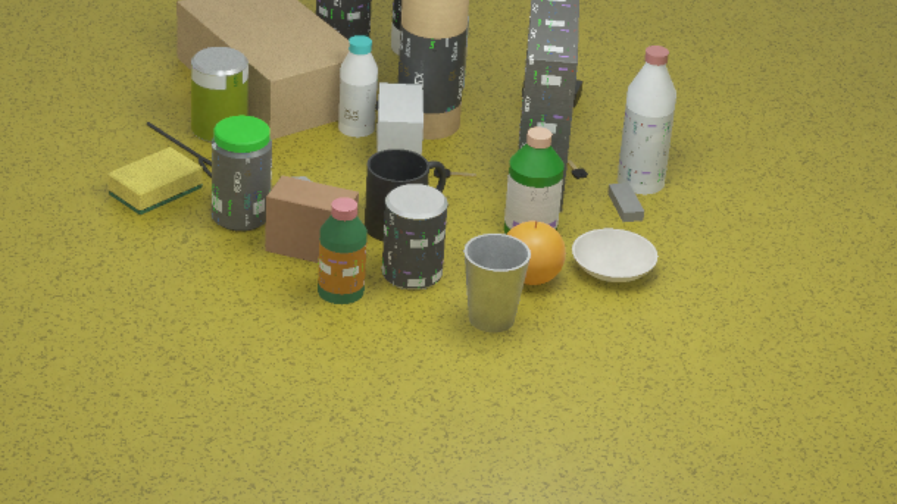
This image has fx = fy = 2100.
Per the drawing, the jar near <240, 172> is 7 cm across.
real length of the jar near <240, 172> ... 14 cm
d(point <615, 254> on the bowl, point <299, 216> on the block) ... 39 cm
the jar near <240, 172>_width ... 7 cm
